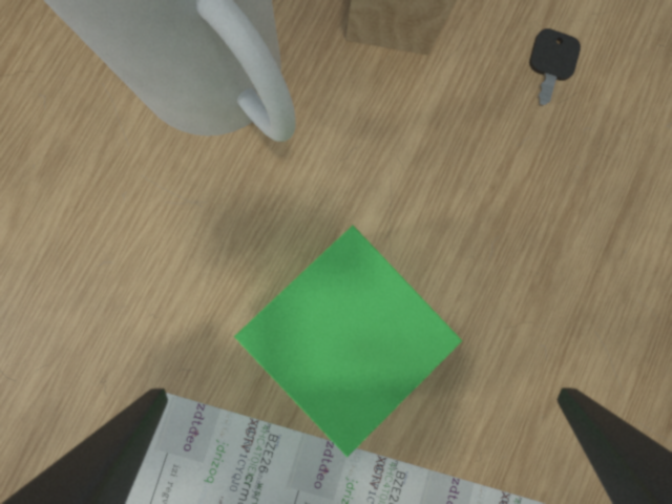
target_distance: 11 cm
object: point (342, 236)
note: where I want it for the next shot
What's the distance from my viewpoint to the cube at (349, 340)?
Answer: 13 cm
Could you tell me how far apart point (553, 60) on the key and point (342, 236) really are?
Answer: 18 cm
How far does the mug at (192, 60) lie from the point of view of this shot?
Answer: 13 cm
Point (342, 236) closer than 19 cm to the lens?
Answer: yes
